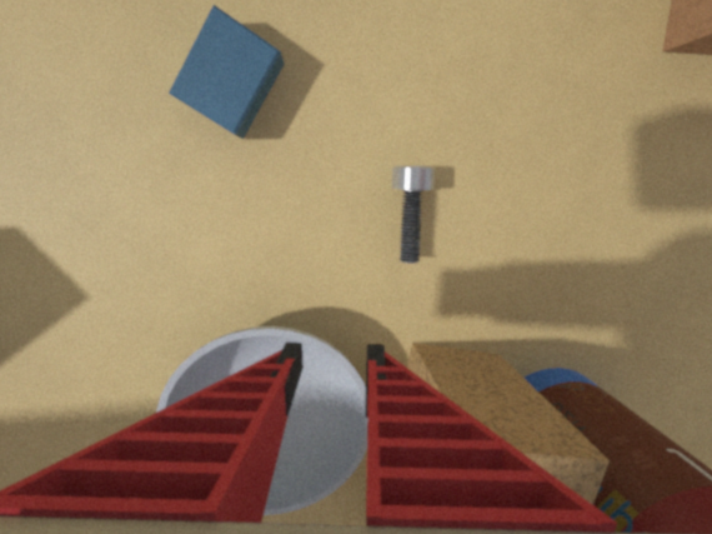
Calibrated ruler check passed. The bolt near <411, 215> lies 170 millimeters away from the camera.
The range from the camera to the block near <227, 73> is 145 millimeters.
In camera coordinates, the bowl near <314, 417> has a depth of 198 millimeters.
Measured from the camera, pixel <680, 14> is 167 millimeters away.
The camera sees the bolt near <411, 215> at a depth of 170 millimeters.
